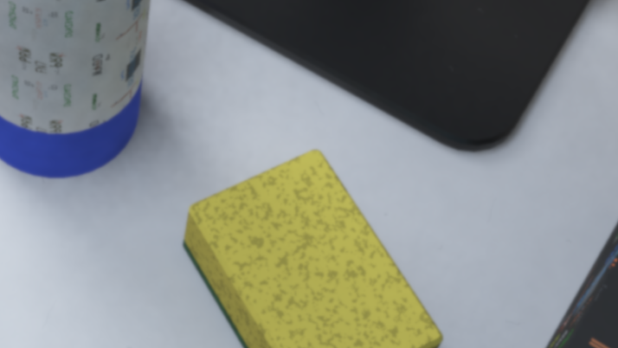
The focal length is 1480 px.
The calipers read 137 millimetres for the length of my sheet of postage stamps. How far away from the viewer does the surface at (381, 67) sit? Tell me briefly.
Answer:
Looks like 705 millimetres.
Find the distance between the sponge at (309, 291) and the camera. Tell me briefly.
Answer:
About 613 millimetres.
